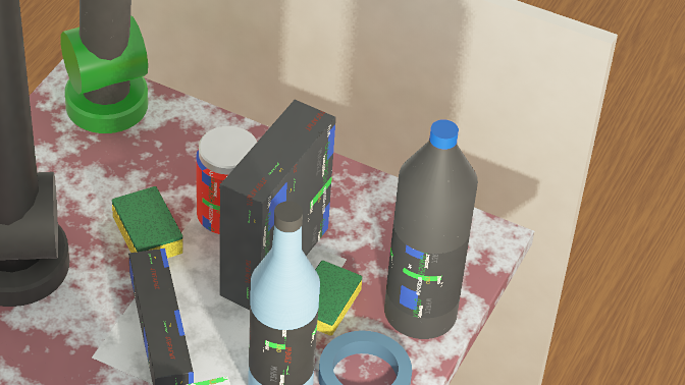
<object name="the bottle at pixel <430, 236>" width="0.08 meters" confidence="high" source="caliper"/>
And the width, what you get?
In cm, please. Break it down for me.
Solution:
Actual span = 8.0 cm (given)
There's nothing to calculate: the width is 8.0 cm.
